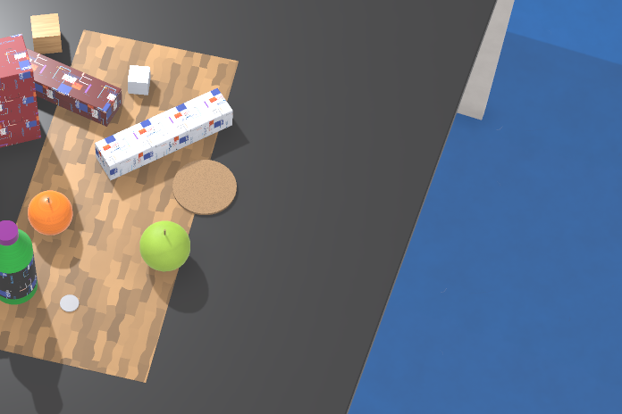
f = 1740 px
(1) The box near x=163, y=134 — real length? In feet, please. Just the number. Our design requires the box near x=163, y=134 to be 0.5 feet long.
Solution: 0.7
